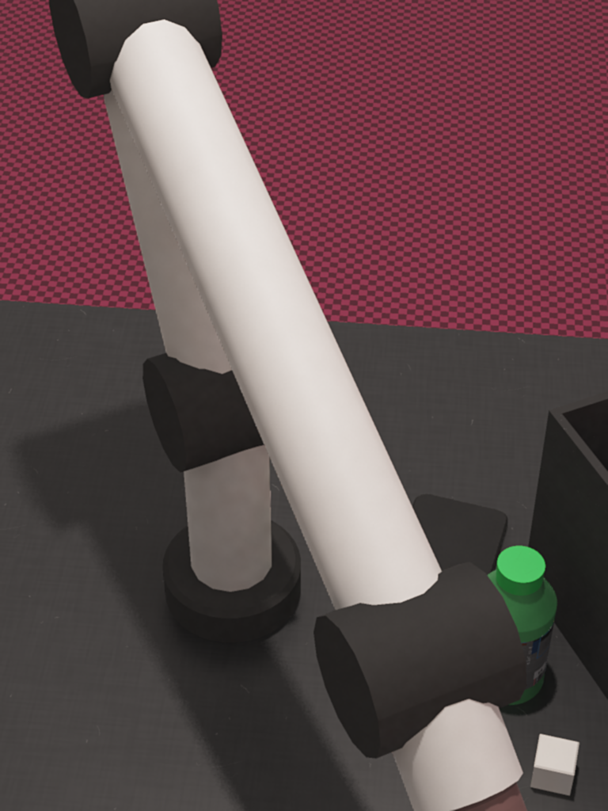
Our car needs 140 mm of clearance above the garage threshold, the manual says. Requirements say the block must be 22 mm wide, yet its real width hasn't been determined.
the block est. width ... 25 mm.
